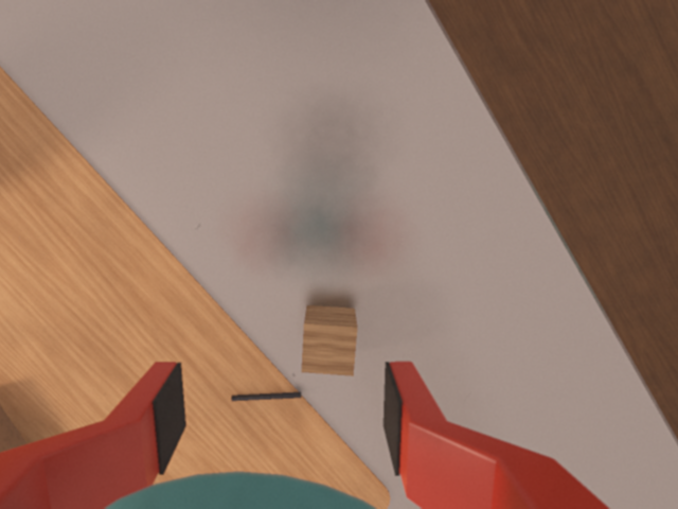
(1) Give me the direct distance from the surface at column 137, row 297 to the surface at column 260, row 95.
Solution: 0.123m.
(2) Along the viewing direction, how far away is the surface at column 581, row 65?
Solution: 1.103m.
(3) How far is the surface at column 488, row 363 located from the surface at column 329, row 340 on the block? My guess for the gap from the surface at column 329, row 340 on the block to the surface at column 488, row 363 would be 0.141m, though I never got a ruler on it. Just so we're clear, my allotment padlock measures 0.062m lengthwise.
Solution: 0.092m.
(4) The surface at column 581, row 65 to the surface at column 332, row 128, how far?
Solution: 1.12m.
